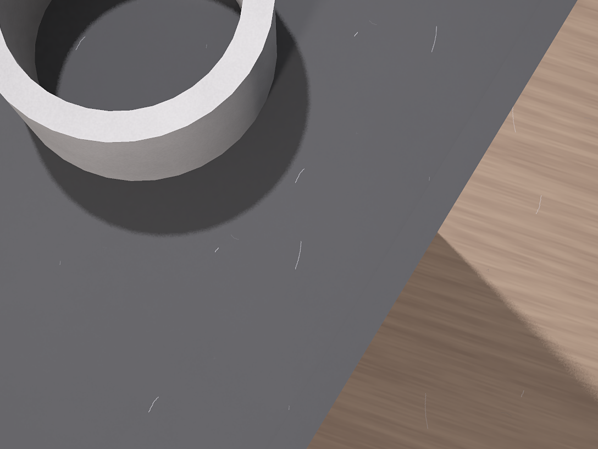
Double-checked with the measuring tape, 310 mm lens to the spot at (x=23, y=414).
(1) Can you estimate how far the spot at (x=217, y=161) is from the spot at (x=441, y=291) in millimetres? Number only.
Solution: 554
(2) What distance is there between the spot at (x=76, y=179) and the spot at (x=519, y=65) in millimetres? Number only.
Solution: 147
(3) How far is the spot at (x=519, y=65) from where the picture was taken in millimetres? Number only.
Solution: 333
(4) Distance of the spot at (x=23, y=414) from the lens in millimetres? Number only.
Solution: 310
